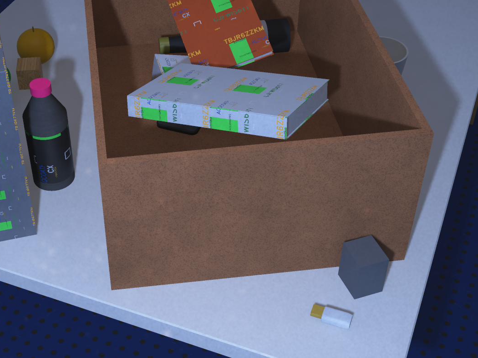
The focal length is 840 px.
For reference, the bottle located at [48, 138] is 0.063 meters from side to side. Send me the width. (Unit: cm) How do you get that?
True size ≈ 6.3 cm (your figure)
Answer: 6.3 cm
